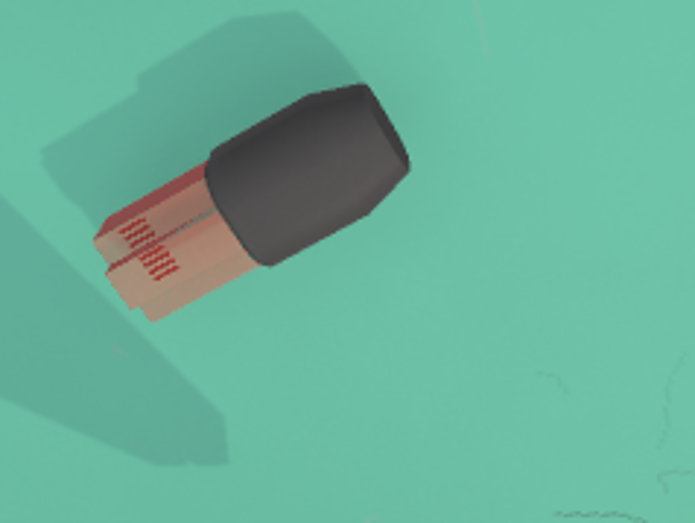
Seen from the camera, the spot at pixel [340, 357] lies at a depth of 127mm.
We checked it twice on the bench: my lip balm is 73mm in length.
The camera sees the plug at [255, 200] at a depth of 103mm.
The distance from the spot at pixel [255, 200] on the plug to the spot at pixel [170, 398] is 38mm.
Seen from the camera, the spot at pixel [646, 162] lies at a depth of 115mm.
